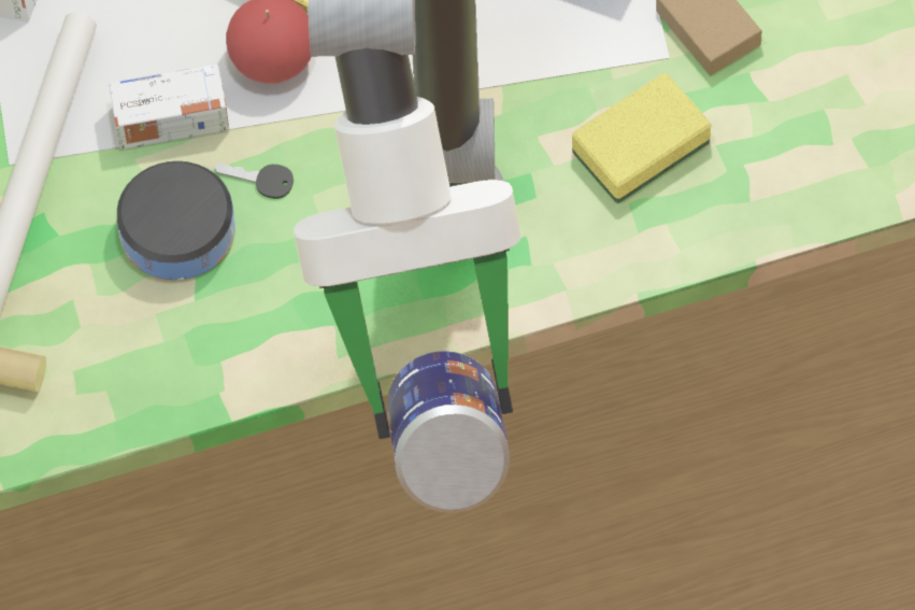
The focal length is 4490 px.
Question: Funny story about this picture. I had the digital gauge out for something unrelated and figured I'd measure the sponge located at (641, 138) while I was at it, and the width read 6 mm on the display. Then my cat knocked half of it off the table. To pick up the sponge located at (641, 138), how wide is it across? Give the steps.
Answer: 6 mm can't be right, so I'll go by the picture.
Depth ~ 332.7 cm
Opposite edges: (618, 102), (664, 172)
Apparent size = sqrt((664 - 618)**2 + (172 - 102)**2) = 84 px
Real size = depth * apparent size / focal length = 332.7 * 84 / 4490 = 6.2 cm
